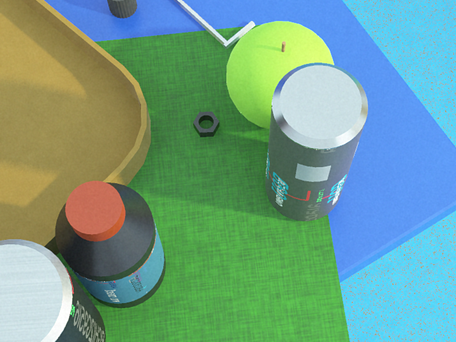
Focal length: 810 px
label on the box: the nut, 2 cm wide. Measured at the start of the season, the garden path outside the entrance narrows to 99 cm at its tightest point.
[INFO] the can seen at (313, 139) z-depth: 48.4 cm
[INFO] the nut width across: 2 cm
